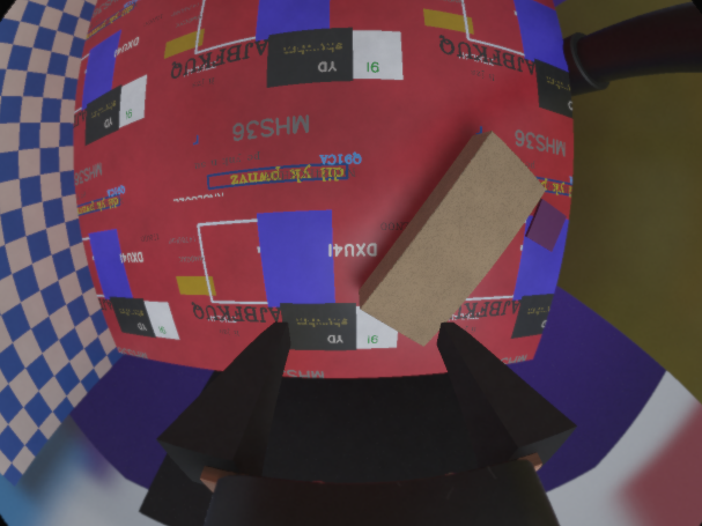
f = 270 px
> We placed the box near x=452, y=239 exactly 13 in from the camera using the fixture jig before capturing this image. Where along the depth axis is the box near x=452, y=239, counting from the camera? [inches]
13 in
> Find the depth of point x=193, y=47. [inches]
11.3 in
